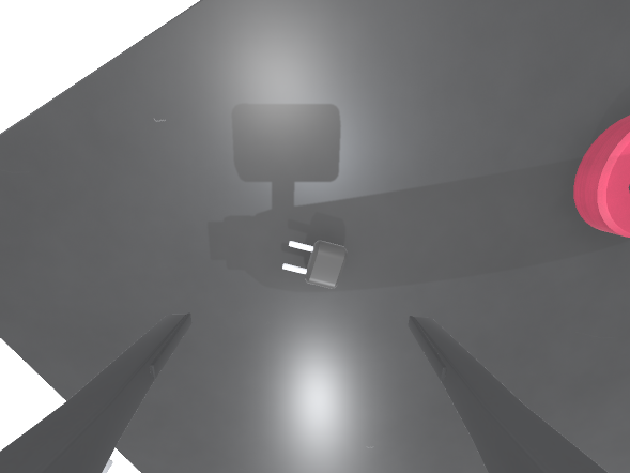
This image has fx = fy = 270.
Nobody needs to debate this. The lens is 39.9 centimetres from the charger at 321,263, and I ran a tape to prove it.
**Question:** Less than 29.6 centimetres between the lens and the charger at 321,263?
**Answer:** no

